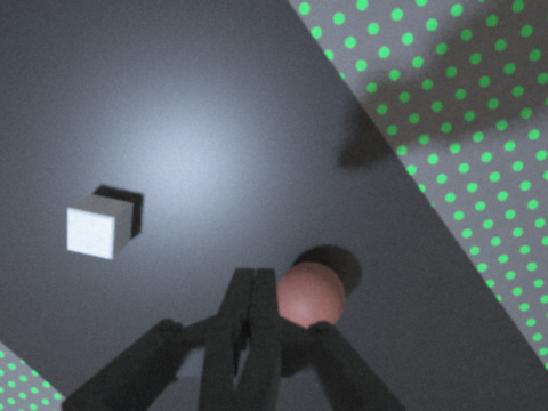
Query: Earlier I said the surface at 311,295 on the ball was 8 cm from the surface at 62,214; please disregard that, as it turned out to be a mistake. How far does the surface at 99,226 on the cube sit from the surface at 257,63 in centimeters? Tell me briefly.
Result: About 13 cm apart.
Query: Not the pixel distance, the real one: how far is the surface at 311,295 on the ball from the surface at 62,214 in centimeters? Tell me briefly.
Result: Looks like 17 cm.
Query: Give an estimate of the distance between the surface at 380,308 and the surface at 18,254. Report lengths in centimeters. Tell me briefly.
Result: Estimated: 25 cm.
